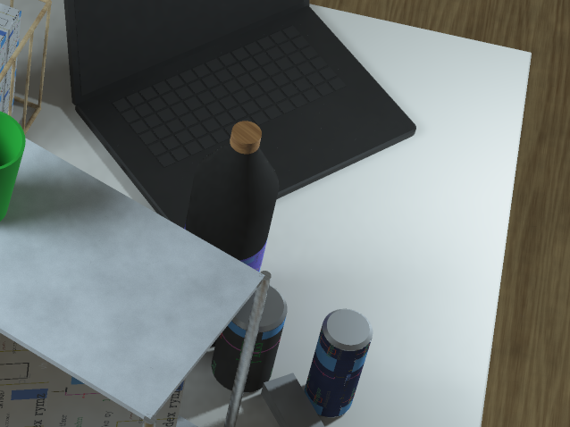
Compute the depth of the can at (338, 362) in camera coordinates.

~2.4 m

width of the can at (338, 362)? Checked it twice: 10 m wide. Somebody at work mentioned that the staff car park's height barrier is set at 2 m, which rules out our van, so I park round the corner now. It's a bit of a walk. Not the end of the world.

That 10 m doesn't fit this picture. I'd estimate 0.05 m.

